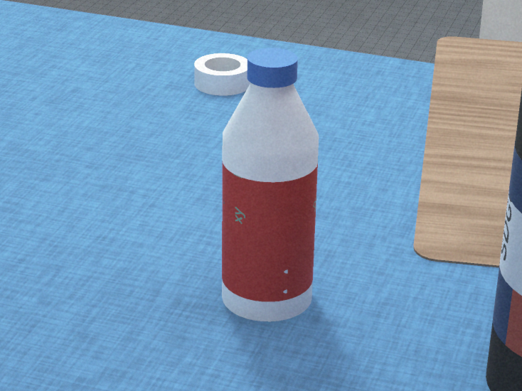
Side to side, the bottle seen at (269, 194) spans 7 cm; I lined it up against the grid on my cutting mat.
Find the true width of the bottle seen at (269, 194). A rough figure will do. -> You said it's 7 cm.
